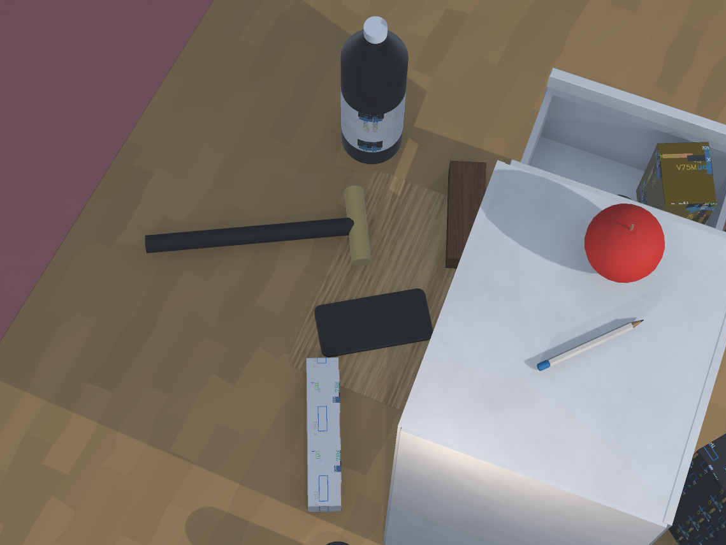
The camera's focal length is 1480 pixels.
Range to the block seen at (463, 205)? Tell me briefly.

Along the camera's viewing axis, the block seen at (463, 205) is 2.05 metres out.

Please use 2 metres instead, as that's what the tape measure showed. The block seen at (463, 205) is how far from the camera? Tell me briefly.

Relative to the camera, the block seen at (463, 205) sits at a depth of 2 metres.

